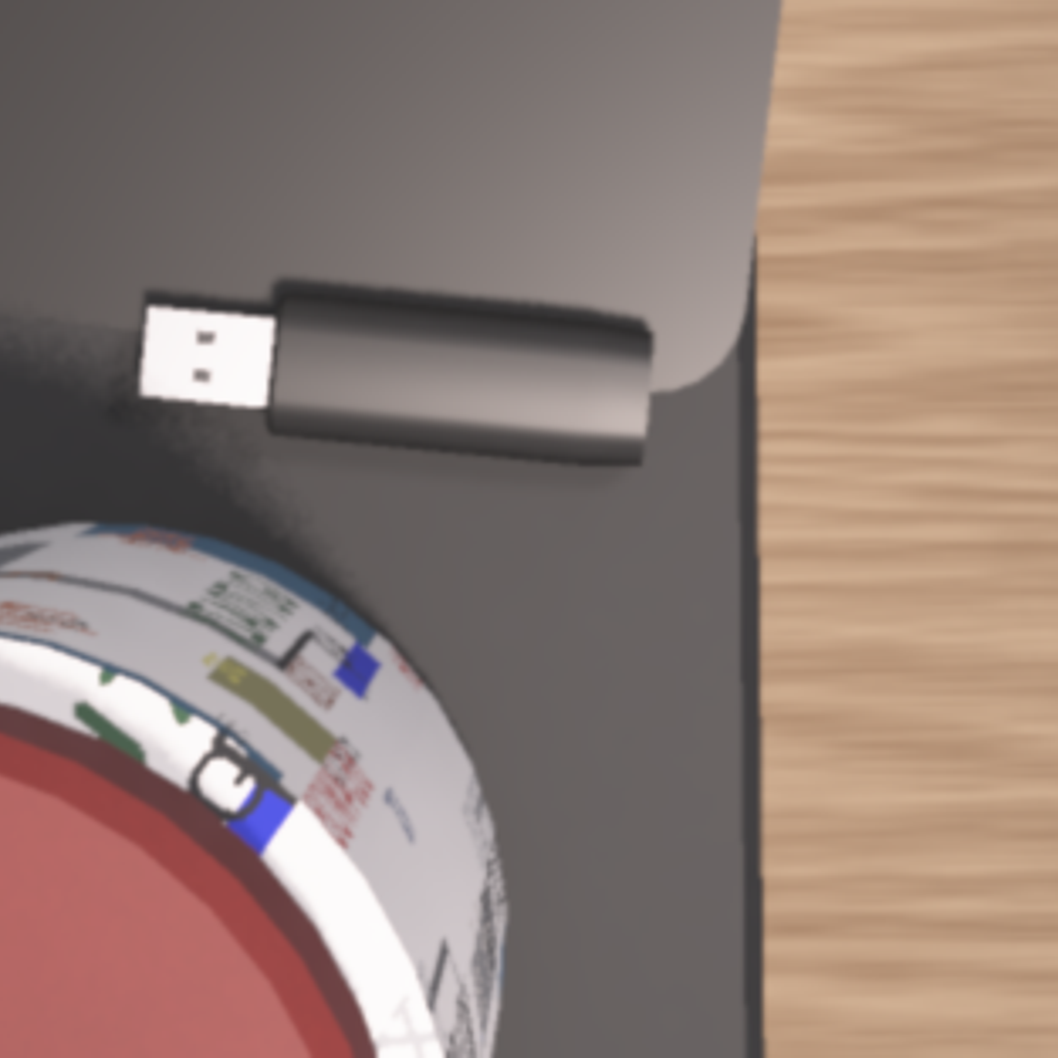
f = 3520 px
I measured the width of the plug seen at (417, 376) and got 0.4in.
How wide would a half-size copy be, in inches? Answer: 0.2in
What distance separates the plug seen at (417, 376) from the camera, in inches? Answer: 10.1in
